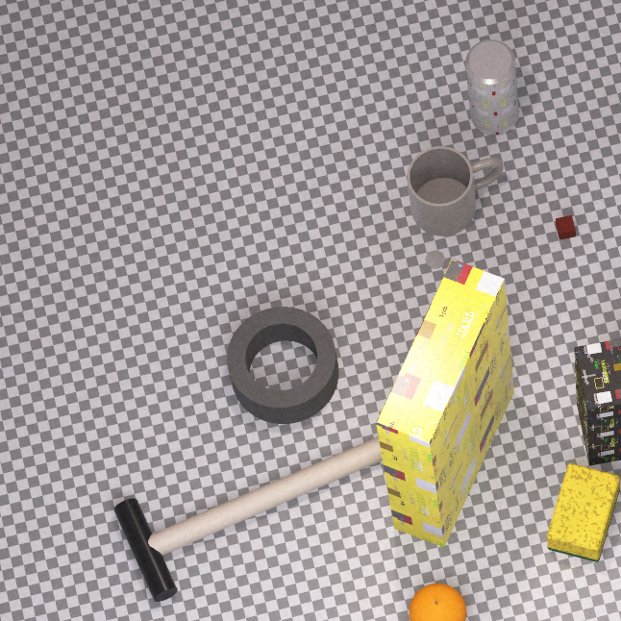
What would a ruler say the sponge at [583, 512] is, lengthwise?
9 centimetres
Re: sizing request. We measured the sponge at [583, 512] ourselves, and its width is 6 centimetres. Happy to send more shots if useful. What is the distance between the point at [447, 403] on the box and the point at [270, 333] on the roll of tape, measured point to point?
41 centimetres
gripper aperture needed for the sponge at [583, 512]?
6 centimetres
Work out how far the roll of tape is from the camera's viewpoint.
449 centimetres
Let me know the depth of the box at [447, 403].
415 centimetres
